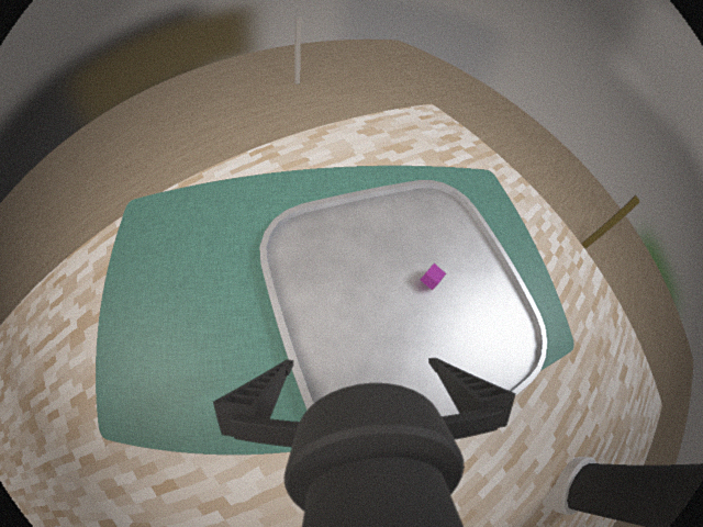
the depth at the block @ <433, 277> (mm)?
268
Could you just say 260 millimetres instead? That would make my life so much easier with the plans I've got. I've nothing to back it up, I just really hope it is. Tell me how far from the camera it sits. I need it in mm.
268
